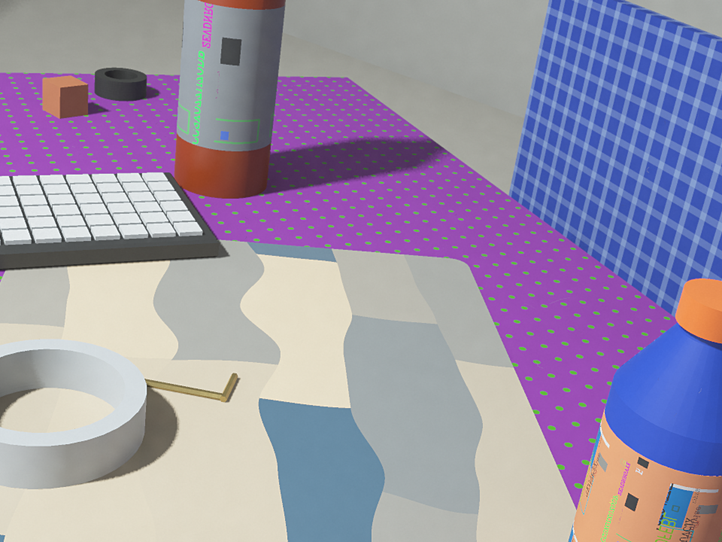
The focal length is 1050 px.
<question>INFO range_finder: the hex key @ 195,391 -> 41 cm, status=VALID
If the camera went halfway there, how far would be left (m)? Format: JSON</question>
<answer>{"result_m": 0.205}</answer>
